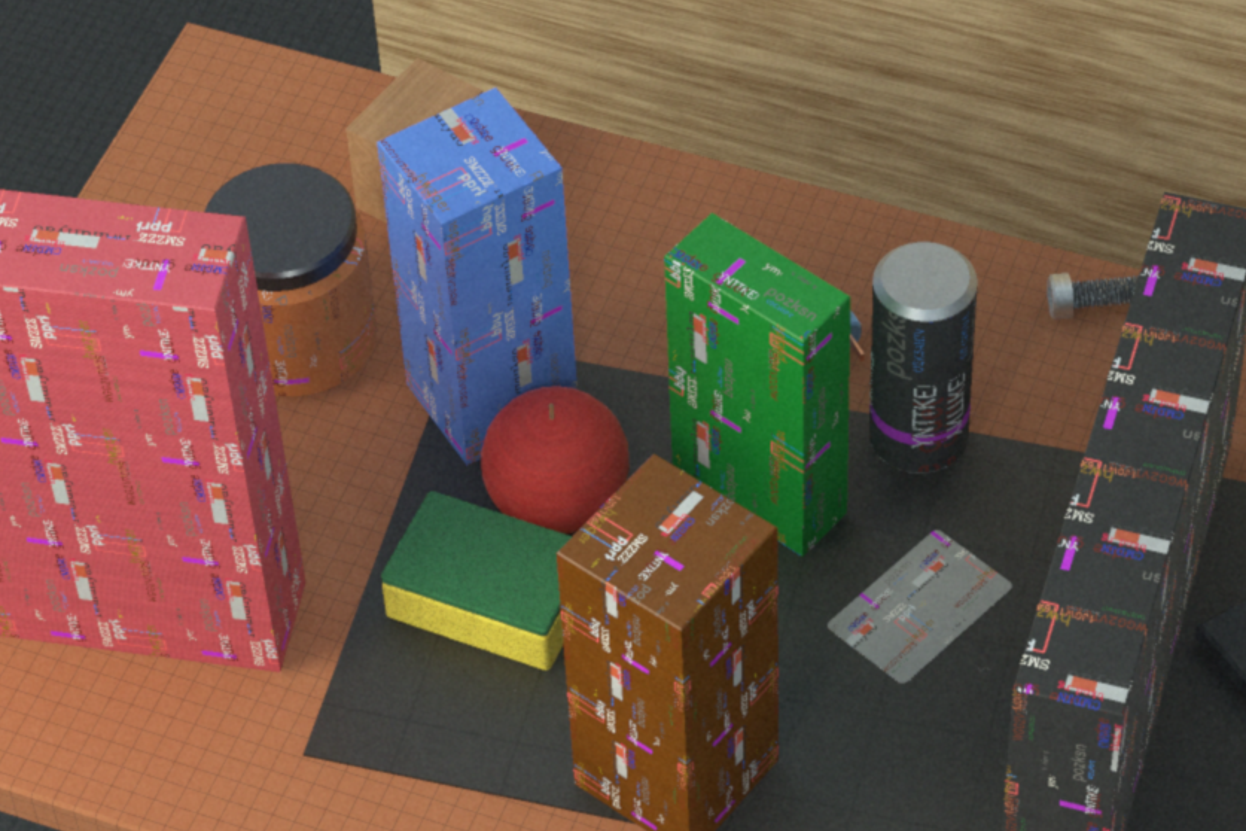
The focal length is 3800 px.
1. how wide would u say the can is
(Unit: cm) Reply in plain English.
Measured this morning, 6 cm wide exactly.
Edge to edge, the can spans 6 cm.
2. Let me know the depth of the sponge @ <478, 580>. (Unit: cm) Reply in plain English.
Measured from the camera, the sponge @ <478, 580> is 221 cm away.
